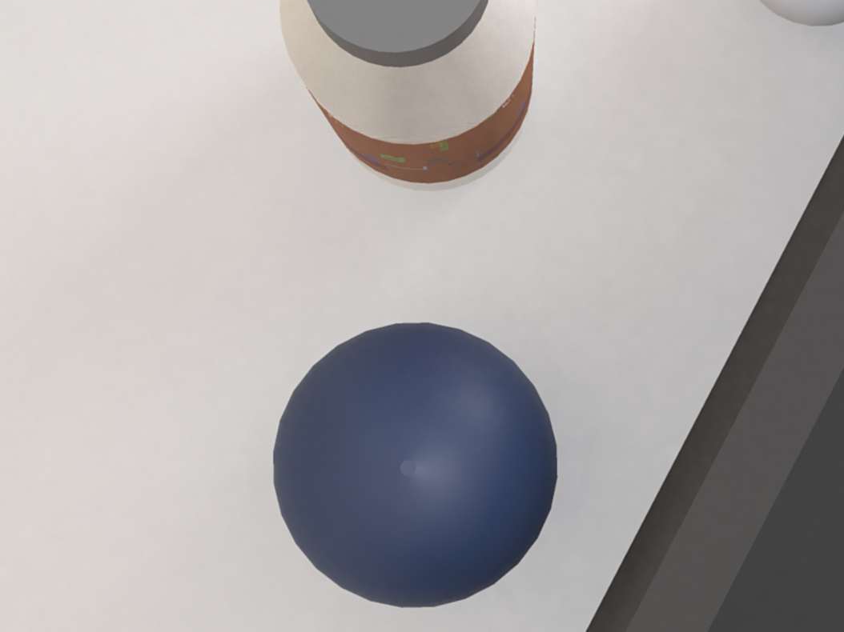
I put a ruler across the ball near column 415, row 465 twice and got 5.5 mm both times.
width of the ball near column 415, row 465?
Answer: Roughly 5.5 cm. The 5.5 mm figure must have the wrong number or unit.
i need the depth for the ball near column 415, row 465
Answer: About 36 cm.
